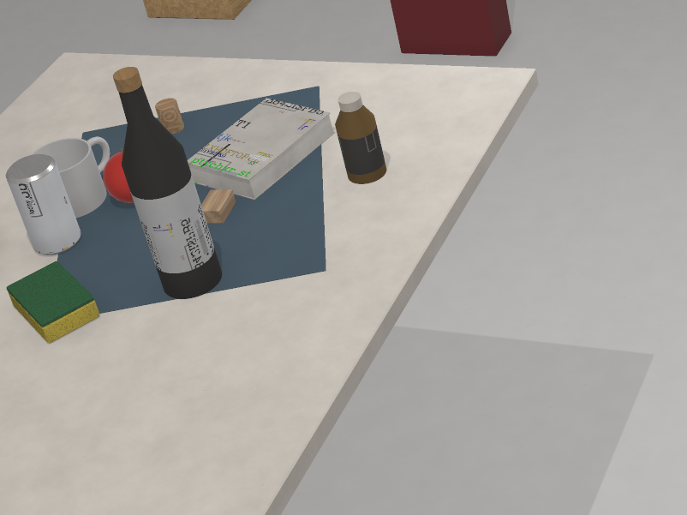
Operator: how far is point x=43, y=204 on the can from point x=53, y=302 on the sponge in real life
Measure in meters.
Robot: 0.16 meters.
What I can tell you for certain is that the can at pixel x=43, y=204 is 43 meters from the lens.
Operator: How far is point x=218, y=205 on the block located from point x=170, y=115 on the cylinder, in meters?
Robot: 0.26 meters.
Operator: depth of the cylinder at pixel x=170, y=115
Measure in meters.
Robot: 2.34 meters.
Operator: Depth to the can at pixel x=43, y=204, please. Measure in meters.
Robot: About 2.11 meters, going by the photo. Is 43 meters a typo?
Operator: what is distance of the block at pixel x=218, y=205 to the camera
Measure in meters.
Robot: 2.14 meters.
